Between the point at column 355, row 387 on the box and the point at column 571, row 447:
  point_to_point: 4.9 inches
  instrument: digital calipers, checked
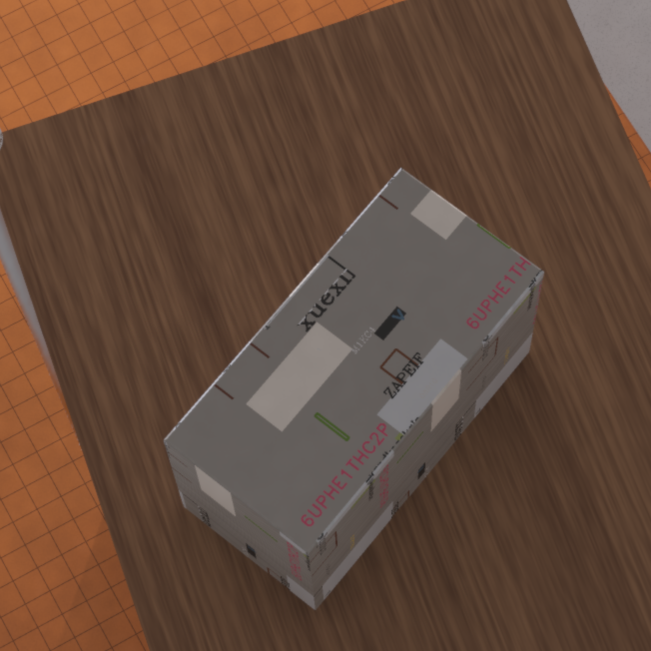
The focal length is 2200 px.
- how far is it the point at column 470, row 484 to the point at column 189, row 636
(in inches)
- The direct distance between the point at column 470, row 484 and the point at column 189, row 636 works out to 5 inches.
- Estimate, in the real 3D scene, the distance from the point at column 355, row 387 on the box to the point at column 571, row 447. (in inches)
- Going straight from the point at column 355, row 387 on the box to the point at column 571, row 447 covers 4.9 inches.
